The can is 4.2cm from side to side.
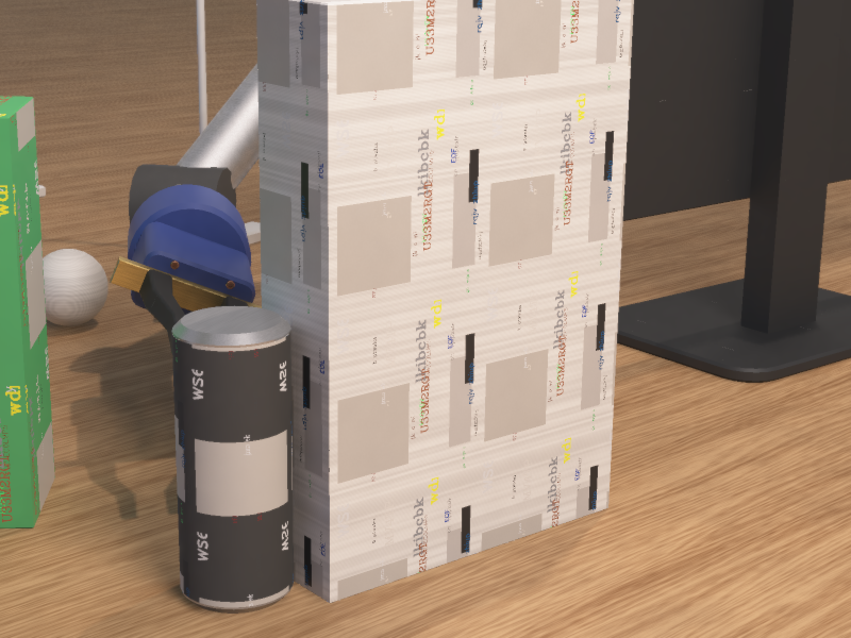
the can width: 4.2cm.
